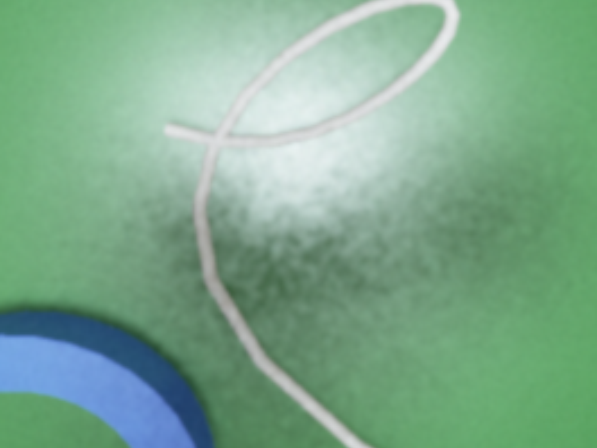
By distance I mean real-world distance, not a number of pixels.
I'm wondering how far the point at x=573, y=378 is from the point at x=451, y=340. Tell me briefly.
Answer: 0.044 m or so.
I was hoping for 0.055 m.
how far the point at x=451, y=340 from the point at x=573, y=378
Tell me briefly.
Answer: It comes to 0.044 m.
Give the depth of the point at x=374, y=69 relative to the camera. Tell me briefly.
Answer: I'd say 0.275 m.
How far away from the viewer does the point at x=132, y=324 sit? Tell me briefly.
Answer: About 0.292 m.
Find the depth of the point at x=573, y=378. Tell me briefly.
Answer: Its depth is about 0.293 m.
